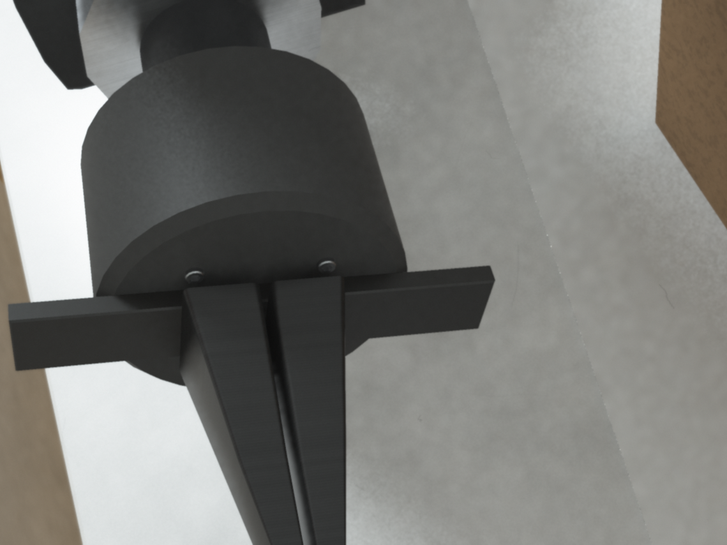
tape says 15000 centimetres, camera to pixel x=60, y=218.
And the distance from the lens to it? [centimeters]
About 53.3 centimetres, going by the photo. Is 15000 centimetres a typo?
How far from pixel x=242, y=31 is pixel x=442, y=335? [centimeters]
15.7 centimetres.
